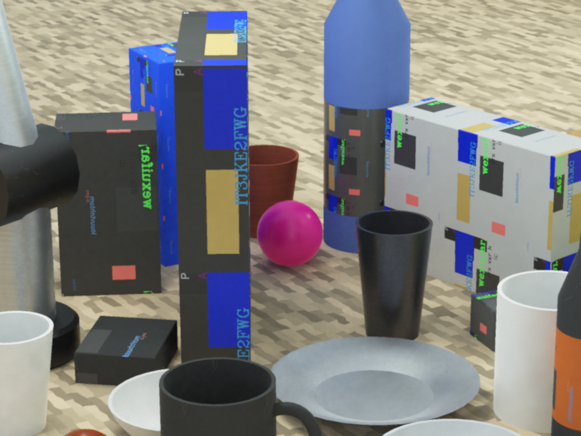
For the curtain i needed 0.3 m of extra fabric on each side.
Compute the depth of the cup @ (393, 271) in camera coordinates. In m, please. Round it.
Maybe 1.6 m.

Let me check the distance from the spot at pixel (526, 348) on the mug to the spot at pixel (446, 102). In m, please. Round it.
It's about 0.4 m.

